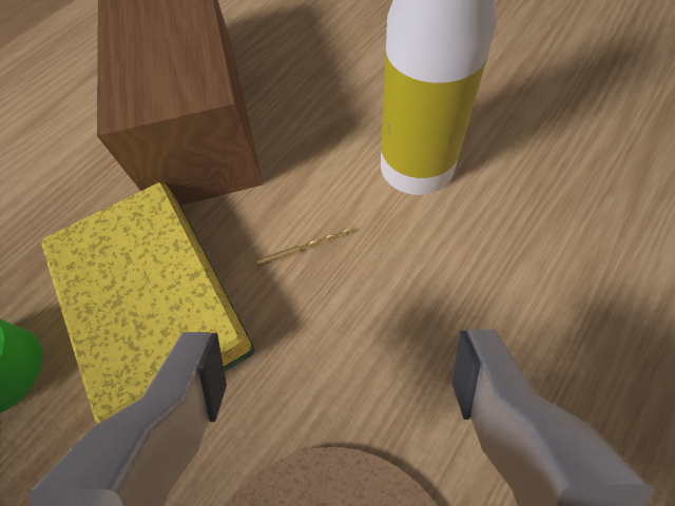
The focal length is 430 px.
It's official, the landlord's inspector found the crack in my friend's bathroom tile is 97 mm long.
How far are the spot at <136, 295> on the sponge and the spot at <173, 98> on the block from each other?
91 mm
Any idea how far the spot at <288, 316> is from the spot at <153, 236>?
75 mm
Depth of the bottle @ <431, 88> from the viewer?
170 mm
